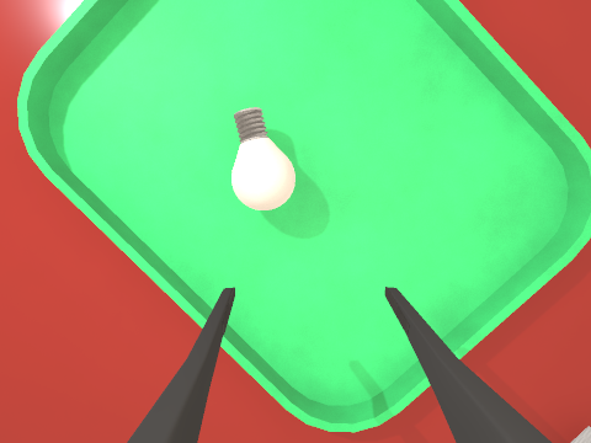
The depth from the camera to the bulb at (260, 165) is 17.3 cm.
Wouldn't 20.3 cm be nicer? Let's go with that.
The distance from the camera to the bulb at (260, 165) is 17.3 cm.
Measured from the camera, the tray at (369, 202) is 21.1 cm away.
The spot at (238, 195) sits 18.3 cm from the camera.
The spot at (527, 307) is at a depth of 22.2 cm.
